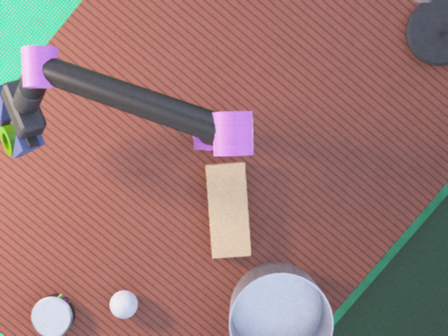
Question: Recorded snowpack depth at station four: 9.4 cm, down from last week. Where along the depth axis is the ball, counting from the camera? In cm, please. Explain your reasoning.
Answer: Actual size ≈ 5.5 cm
Edge pixels: (110, 304), (137, 304)
Size in the image = 137 - 110 = 27 px
Focal length ≈ 630 px
Distance = focal length * actual size / size in the image = 630 * 5.5 / 27 = 128.3 cm
